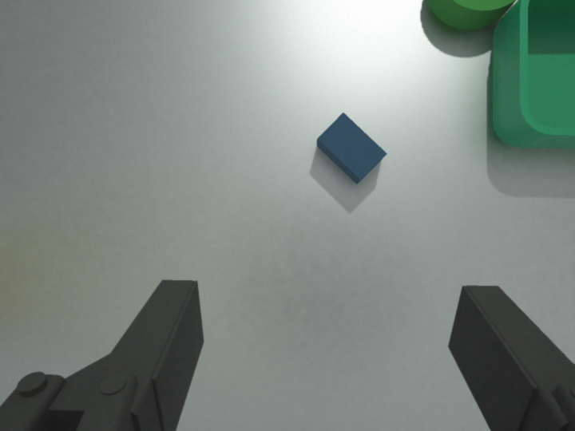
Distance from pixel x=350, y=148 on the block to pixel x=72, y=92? Approx. 216 mm.
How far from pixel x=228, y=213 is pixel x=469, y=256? Approx. 172 mm.
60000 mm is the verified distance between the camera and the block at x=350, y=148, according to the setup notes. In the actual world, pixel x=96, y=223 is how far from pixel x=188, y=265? Approx. 78 mm.
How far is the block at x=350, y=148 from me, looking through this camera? About 248 mm, going by the photo. Is 60000 mm a typo?
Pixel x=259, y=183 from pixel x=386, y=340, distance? Approx. 142 mm.
